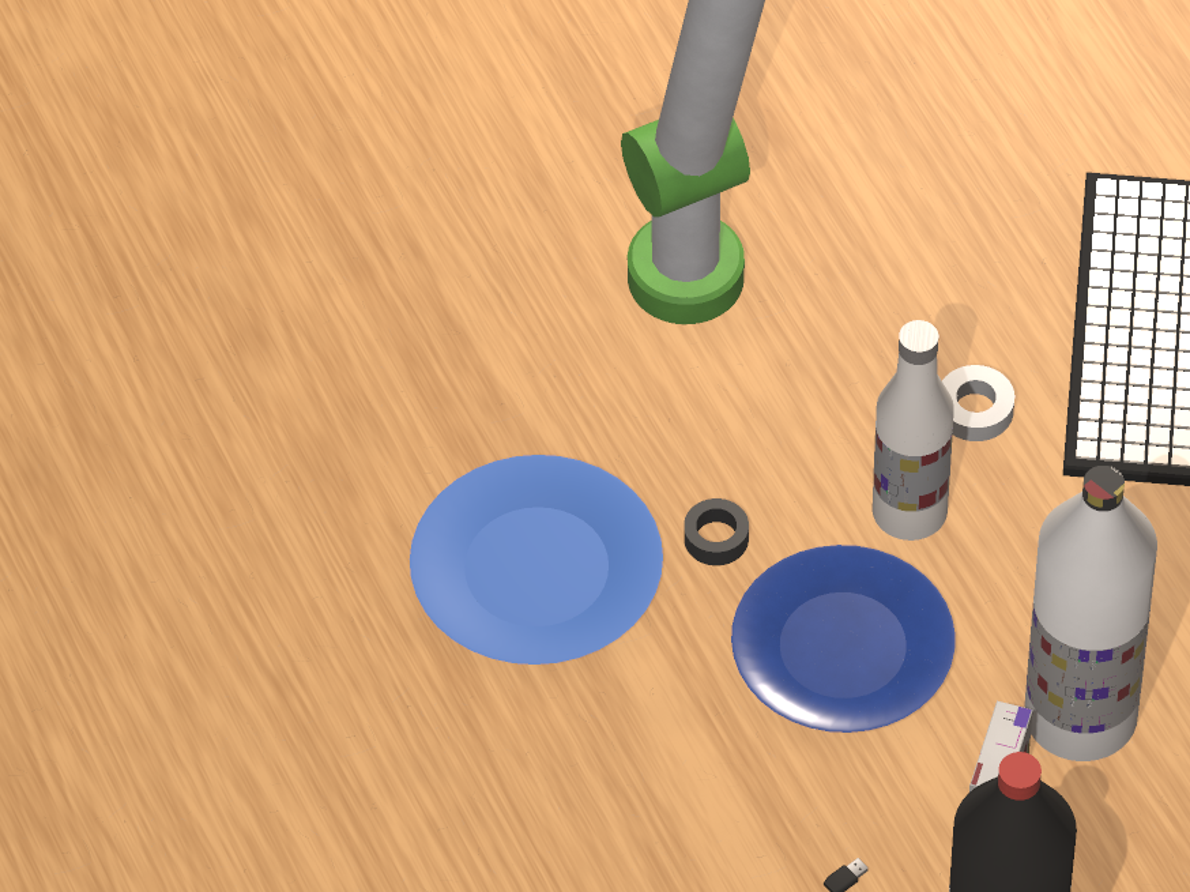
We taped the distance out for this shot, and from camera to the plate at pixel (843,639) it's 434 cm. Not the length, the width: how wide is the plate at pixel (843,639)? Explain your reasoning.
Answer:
Depth = 434.0 cm, as given
Endpoints: (731, 638), (953, 638)
Size in the image = 953 - 731 = 222 px
Focal length ≈ 5590 px
Real size = depth × size in the image / focal length = 434.0 × 222 / 5590 = 17.2 cm
